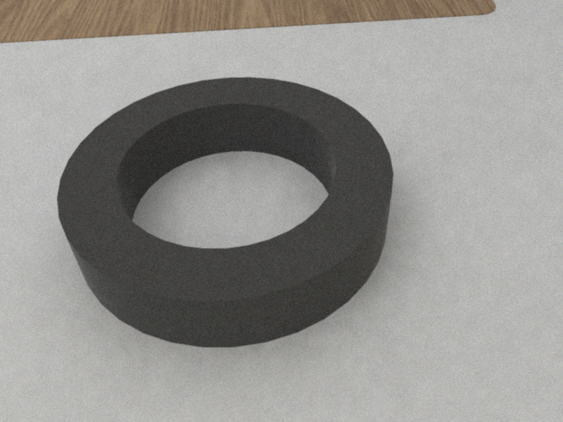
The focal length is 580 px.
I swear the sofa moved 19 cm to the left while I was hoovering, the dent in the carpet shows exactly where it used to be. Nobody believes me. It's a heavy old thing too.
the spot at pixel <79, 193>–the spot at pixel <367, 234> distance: 10 cm
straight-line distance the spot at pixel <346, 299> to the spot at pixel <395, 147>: 8 cm
